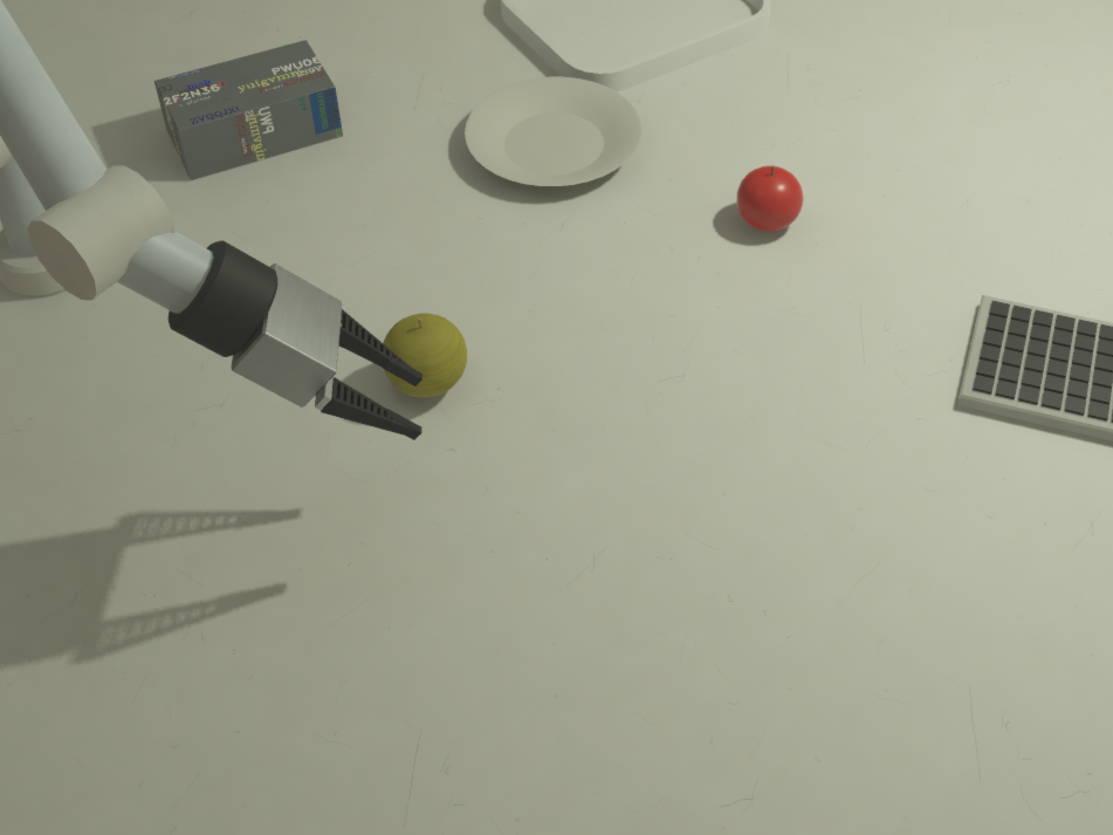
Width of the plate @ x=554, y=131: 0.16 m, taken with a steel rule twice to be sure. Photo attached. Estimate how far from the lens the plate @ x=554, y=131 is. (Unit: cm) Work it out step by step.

True span = 16.0 cm (from the question)
Opposite edges: (465, 131), (641, 131)
Apparent span = 641 - 465 = 176 px
Focal length ≈ 1520 px
Depth = focal length × true span / apparent span = 1520 × 16.0 / 176 = 138.2 cm
